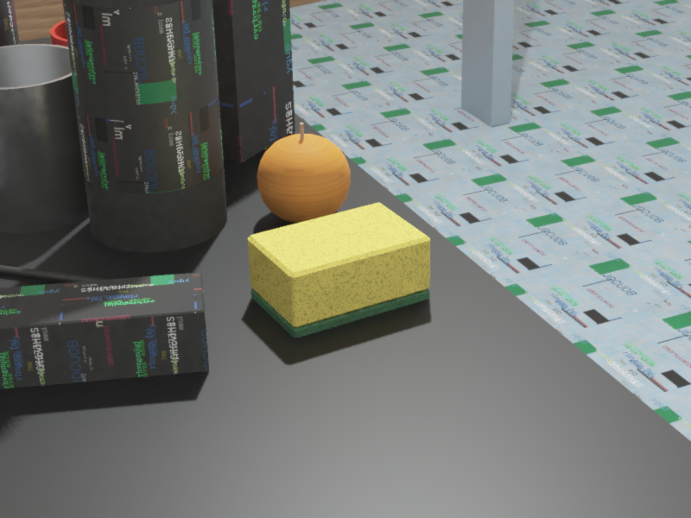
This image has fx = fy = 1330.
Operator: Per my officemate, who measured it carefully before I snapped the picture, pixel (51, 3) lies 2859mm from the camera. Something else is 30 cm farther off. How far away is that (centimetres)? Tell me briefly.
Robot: Going by the figure you gave, it's 315.9 cm.
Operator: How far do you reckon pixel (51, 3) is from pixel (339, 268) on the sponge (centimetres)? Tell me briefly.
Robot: Straight line: 245.7 cm.
